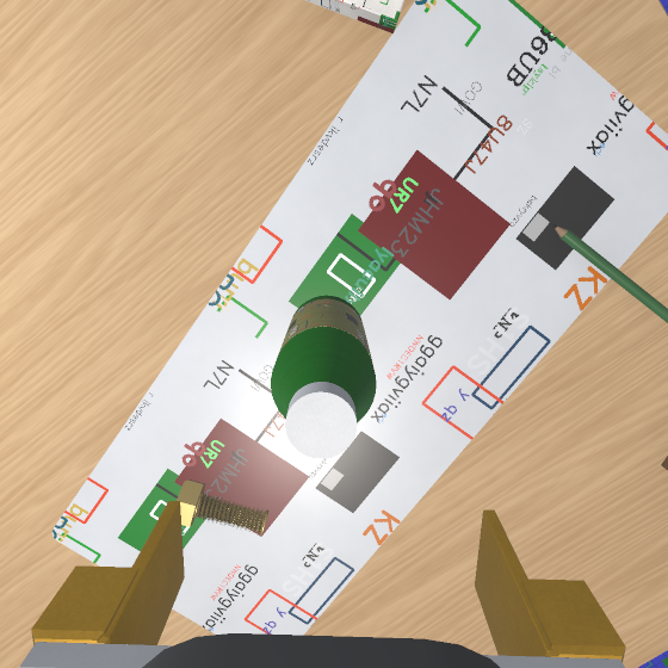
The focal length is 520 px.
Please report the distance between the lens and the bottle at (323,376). 9.3 inches or so.
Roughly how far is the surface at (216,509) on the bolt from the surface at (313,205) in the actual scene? Straight line: 9.2 inches.
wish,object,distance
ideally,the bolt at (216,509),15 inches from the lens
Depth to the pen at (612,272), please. Around 14.3 inches.
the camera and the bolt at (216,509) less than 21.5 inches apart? Yes.
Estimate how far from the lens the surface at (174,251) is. About 14.5 inches.
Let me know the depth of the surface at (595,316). The surface at (595,316) sits about 14.9 inches away.
